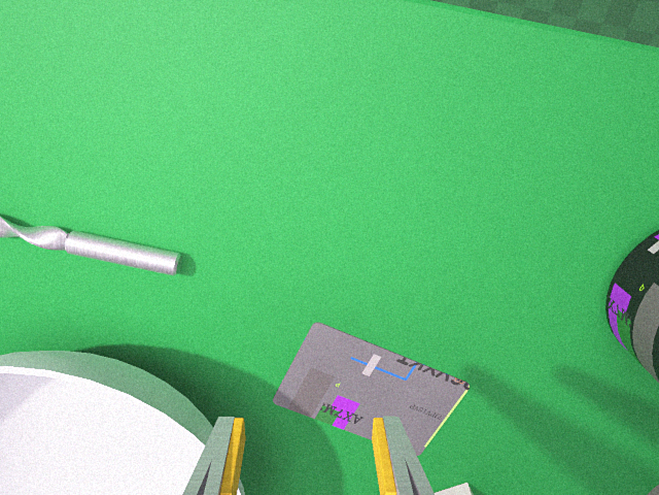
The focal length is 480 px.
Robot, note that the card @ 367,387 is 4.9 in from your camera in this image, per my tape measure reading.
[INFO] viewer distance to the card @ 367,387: 4.9 in
